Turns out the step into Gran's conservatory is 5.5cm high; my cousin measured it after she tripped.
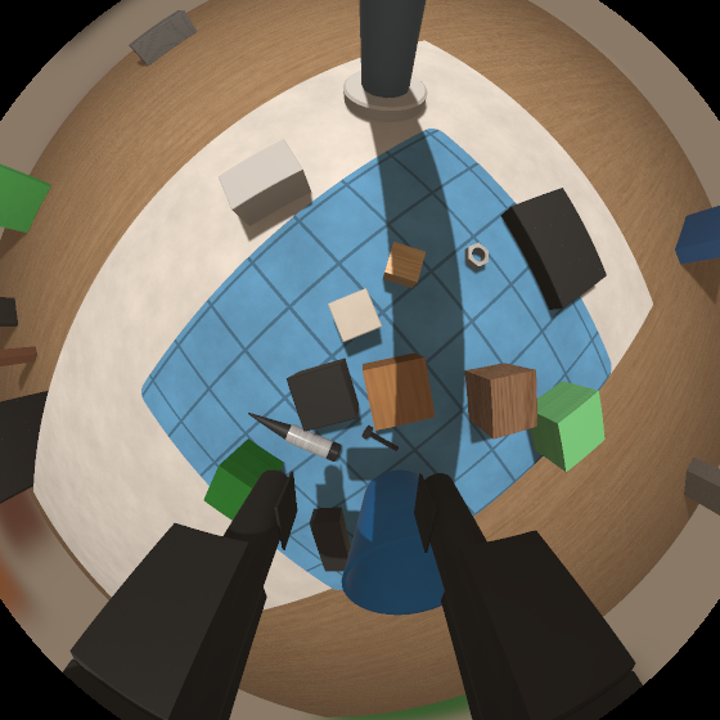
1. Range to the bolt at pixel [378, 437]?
22cm
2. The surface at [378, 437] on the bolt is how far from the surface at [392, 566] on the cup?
11.6cm
